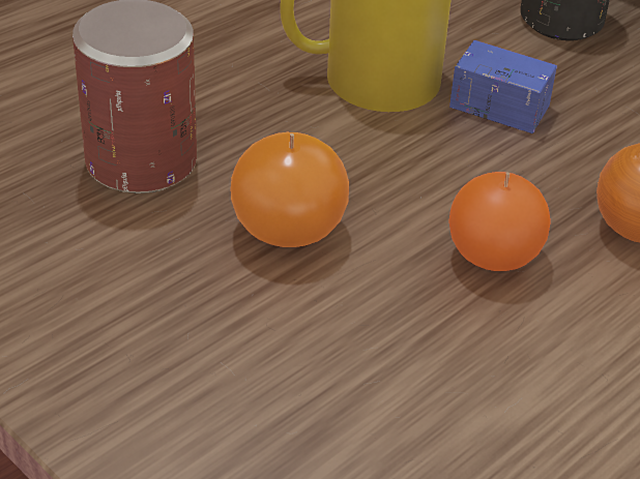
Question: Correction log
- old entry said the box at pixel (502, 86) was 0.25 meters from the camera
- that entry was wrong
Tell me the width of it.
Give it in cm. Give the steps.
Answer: Distance from the camera ≈ 96.2 cm
Endpoints: (454, 71), (549, 101)
Apparent size = sqrt((549 - 454)^2 + (101 - 71)^2) = 100 px
Focal length ≈ 1300 px
Real size = distance from the camera * apparent size / focal length = 96.2 * 100 / 1300 = 7.4 cm
